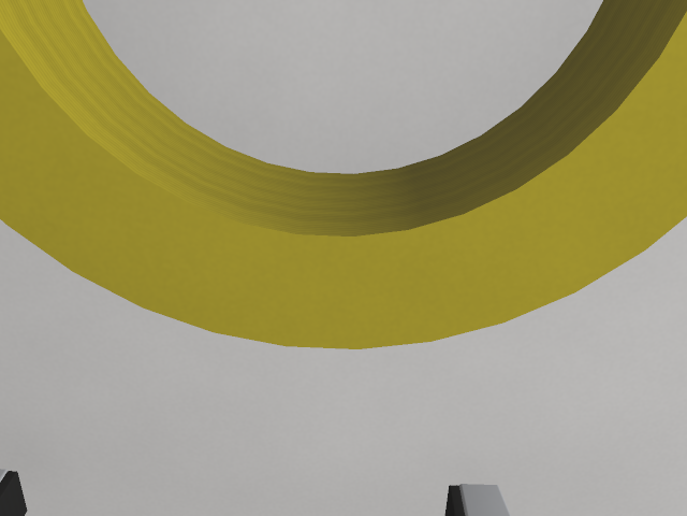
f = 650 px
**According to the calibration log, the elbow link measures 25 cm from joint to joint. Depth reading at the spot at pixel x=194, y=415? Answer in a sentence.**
That's 12 cm.

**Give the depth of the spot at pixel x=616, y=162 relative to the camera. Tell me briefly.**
Around 7.3 cm.

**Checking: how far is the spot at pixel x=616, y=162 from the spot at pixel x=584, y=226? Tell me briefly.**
About 0.8 cm apart.

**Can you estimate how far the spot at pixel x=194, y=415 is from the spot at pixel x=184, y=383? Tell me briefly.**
Straight line: 0.7 cm.

